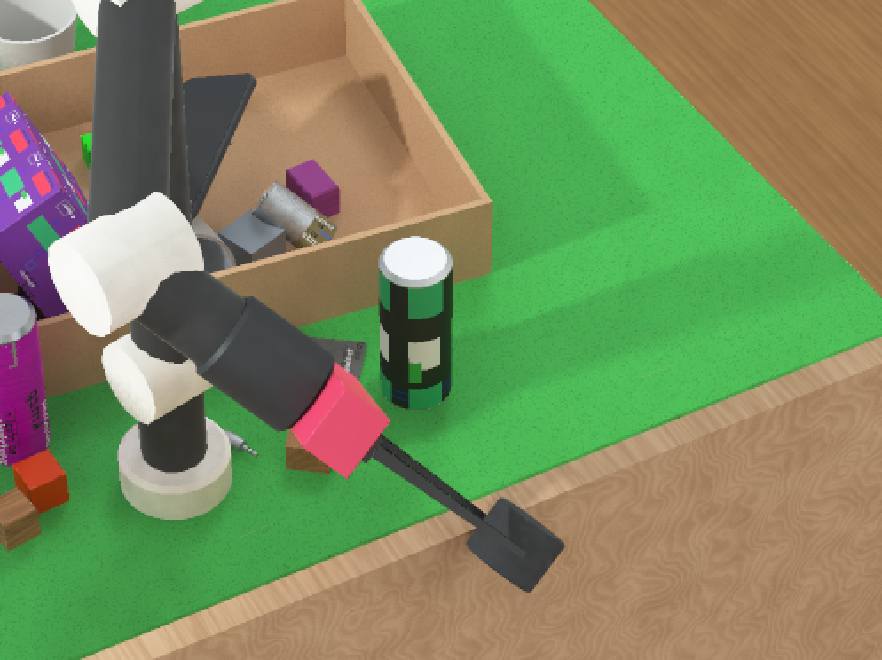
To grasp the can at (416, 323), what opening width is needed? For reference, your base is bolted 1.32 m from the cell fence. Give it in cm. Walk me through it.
Distance from the camera ~ 210.3 cm
Endpoints: (380, 323), (451, 323)
Size in the image = 451 - 380 = 71 px
Focal length ~ 2900 px
Real size = distance from the camera * size in the image / focal length = 210.3 * 71 / 2900 = 5.1 cm
